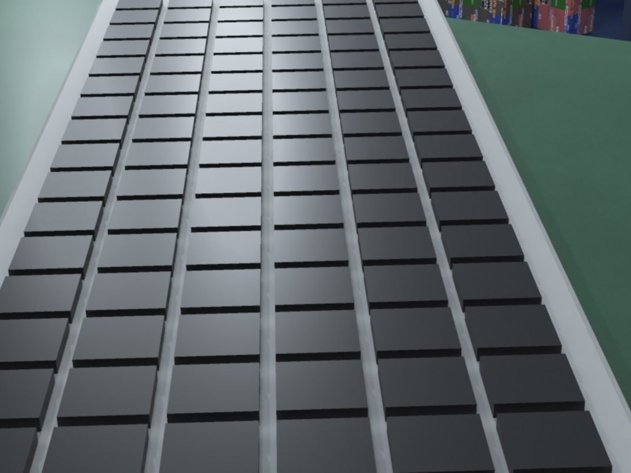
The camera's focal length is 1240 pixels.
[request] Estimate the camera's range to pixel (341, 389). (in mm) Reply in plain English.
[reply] That's 222 millimeters.
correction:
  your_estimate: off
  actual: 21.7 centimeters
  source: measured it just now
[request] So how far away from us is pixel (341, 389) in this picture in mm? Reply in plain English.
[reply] It's 217 millimeters away.
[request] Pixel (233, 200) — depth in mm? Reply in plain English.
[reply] That's 291 millimeters.
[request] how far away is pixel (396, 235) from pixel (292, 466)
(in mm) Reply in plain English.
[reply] 87 millimeters
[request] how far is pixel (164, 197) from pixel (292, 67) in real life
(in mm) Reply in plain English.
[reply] Straight line: 100 millimeters.
